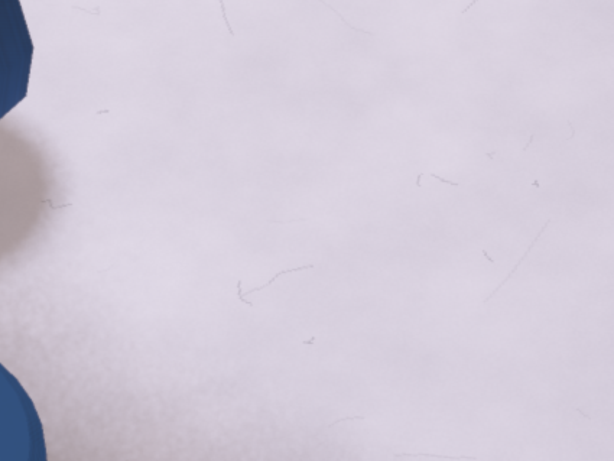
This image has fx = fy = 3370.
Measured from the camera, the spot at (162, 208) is 100.3 centimeters away.
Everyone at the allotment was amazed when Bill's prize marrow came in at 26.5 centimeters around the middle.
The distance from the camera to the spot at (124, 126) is 102.9 centimeters.
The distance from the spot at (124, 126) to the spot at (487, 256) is 12.3 centimeters.
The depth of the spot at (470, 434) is 93.7 centimeters.
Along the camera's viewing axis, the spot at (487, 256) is 98.7 centimeters out.
